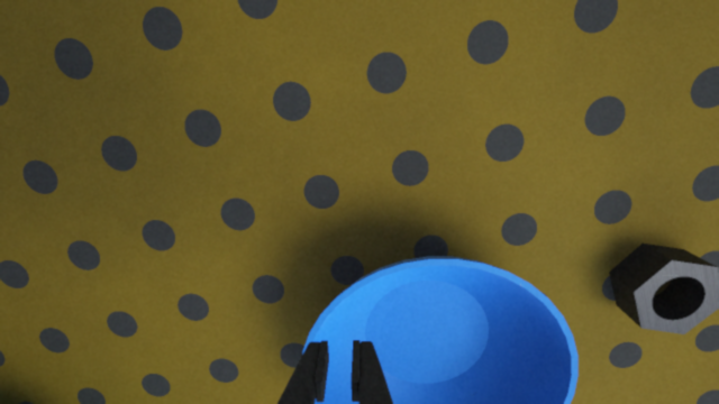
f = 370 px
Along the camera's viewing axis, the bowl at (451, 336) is 8.3 inches out.
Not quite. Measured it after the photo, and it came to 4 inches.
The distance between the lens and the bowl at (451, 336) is 4 inches.
